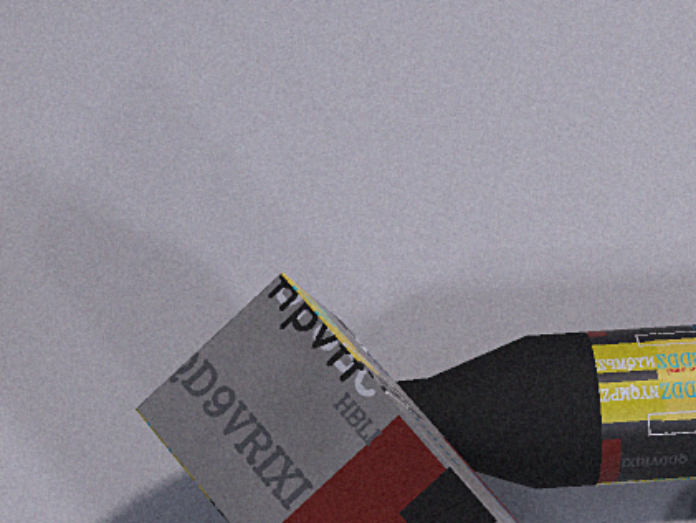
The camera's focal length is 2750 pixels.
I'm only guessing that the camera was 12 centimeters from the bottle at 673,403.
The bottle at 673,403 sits 105 centimeters from the camera.
